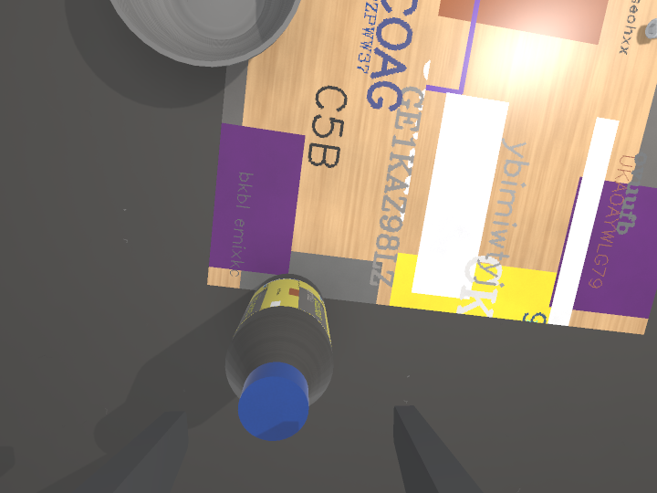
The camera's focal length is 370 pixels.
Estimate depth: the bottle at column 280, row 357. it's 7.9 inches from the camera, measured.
7.9 inches
